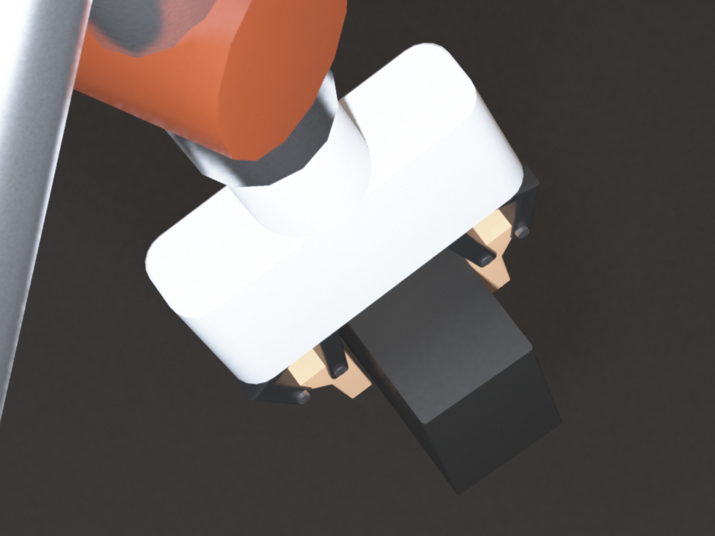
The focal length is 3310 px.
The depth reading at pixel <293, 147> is 932 millimeters.
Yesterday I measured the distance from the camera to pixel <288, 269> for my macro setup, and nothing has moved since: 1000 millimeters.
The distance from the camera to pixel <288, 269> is 1000 millimeters.
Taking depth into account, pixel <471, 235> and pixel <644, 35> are 941 millimeters apart.
